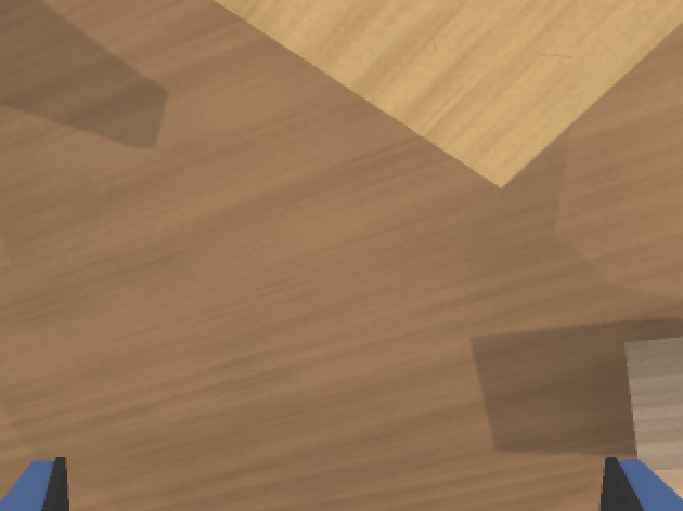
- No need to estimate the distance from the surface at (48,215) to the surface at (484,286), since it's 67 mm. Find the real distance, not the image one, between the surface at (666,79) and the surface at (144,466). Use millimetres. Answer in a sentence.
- The segment joining the surface at (666,79) and the surface at (144,466) has a length of 115 mm.
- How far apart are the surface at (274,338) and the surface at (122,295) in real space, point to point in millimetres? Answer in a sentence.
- Measured point to point, the surface at (274,338) and the surface at (122,295) are 25 mm apart.
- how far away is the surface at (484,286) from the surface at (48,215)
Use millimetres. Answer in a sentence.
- As the crow flies, the surface at (48,215) to the surface at (484,286) is 67 mm.
